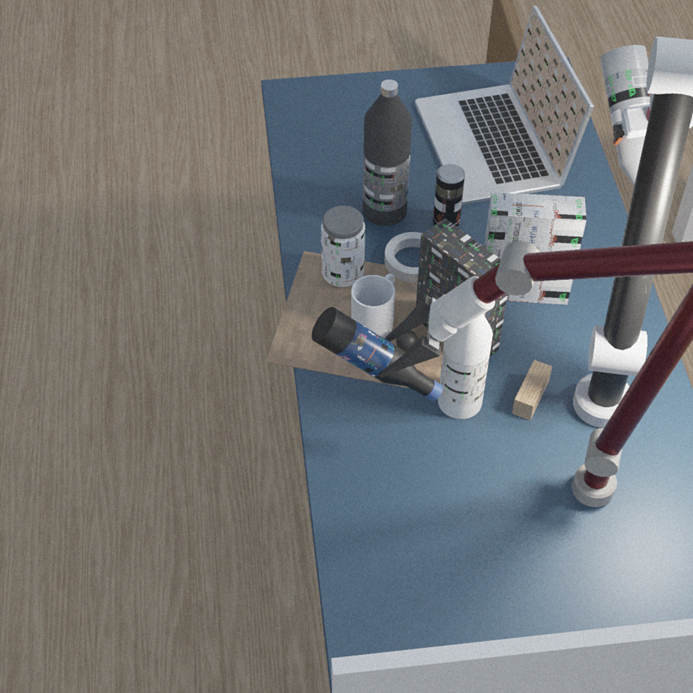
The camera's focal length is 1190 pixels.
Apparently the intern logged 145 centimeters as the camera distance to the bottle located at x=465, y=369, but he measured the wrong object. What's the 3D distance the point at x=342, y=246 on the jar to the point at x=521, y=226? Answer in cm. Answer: It's about 32 centimeters.
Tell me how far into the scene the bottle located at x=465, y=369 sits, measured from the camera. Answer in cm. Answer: Roughly 194 centimeters from the viewpoint.
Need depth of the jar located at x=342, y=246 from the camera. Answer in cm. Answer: 214 centimeters from the camera.
